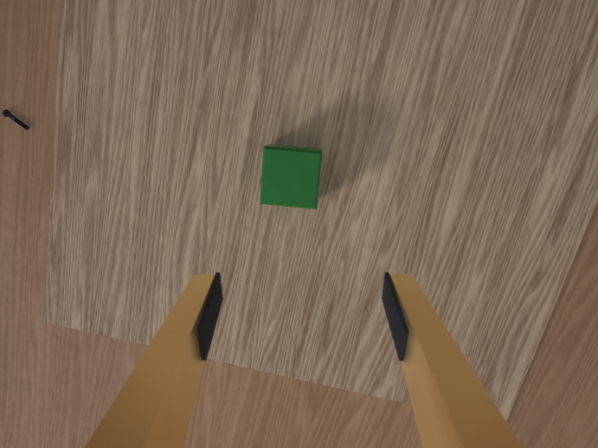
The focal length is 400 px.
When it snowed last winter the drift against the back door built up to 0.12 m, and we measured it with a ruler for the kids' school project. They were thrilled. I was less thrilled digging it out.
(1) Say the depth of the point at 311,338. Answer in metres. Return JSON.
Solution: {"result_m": 0.312}
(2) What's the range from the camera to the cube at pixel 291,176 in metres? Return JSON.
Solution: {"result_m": 0.246}
